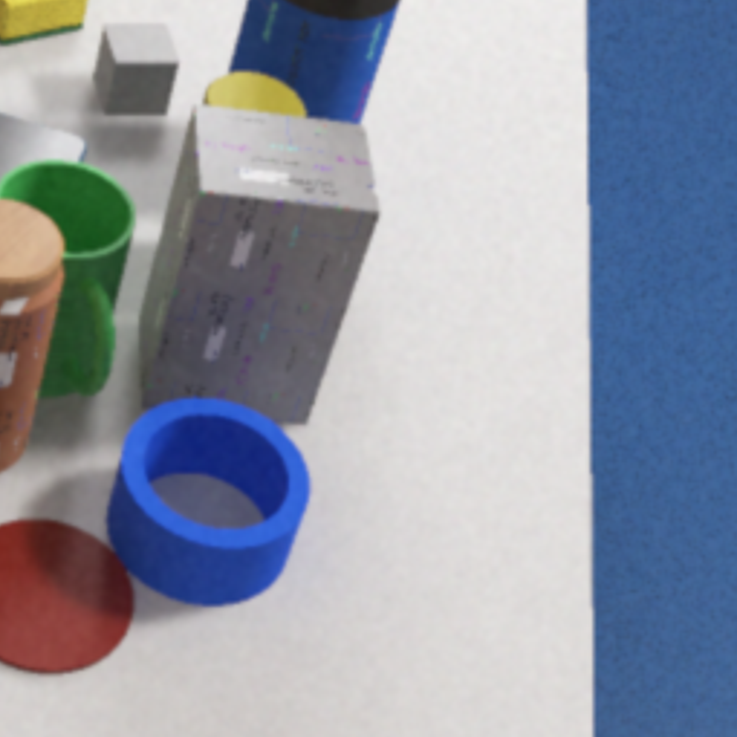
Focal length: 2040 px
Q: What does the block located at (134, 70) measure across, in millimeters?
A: 52 mm
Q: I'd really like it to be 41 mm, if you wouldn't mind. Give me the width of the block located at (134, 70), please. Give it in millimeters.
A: 52 mm
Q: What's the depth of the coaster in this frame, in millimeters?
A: 1016 mm
